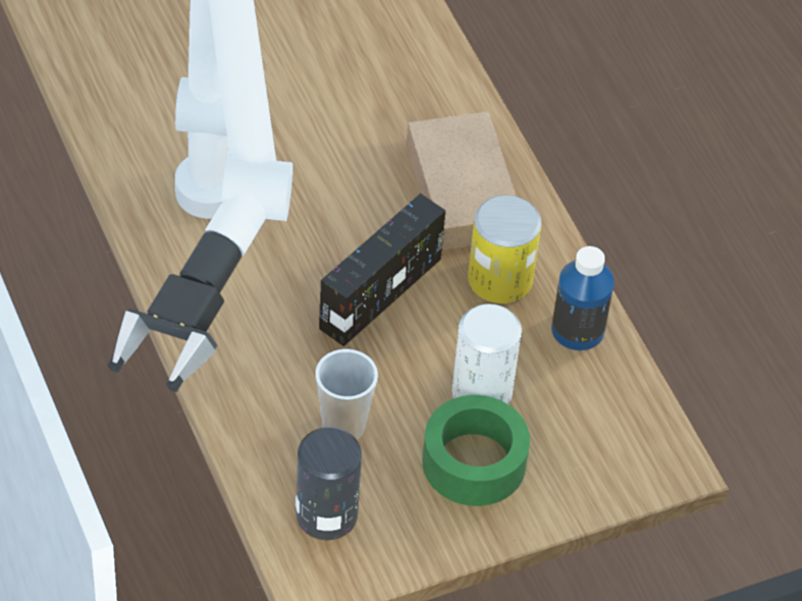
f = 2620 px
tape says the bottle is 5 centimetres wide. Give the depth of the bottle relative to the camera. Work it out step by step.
True size ~ 5.0 cm (your figure)
Edge pixels: (556, 293), (609, 303)
Apparent size = sqrt((609 - 556)**2 + (303 - 293)**2) = 54 px
Depth = focal length * true size / apparent size = 2620 * 5.0 / 54 = 242.6 cm
